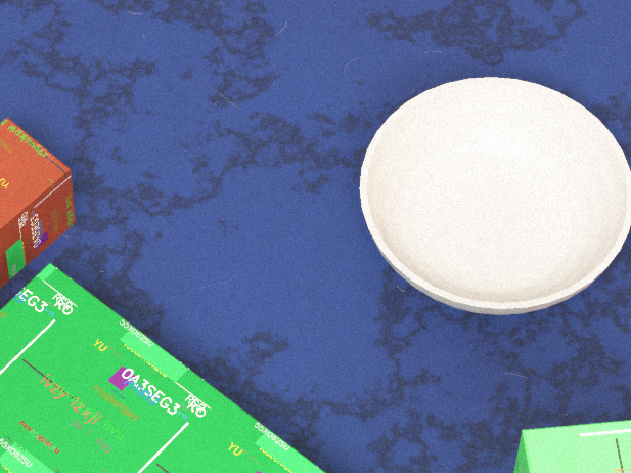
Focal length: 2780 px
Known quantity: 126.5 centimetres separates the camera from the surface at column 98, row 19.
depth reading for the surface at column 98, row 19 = 126.5 centimetres.
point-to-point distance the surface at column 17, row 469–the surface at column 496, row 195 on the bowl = 26.1 centimetres.
